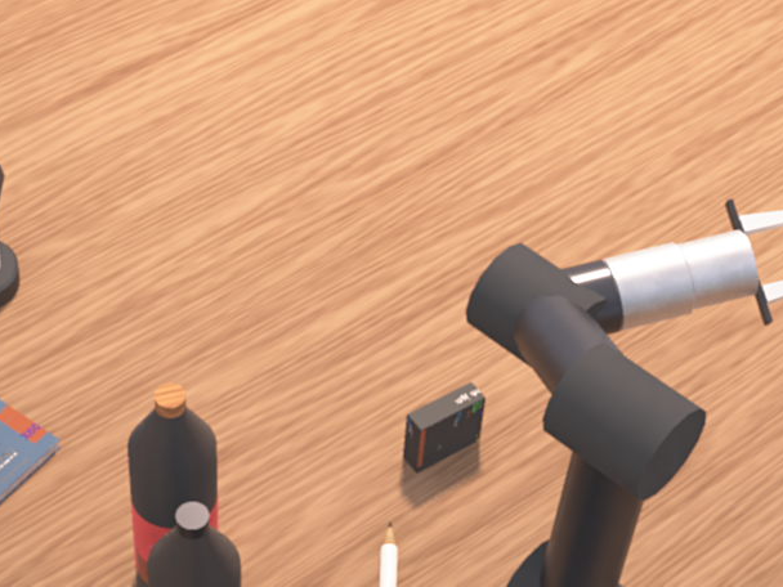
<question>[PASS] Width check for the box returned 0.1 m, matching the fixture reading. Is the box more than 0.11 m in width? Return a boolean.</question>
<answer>false</answer>
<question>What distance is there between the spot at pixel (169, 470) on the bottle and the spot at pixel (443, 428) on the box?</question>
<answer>0.4 m</answer>
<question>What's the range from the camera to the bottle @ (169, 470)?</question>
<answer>Depth: 1.91 m.</answer>
